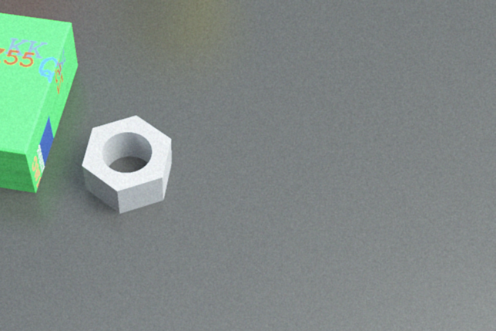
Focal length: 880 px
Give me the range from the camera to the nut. around 14.3 in
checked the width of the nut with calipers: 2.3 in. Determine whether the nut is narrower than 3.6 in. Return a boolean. true
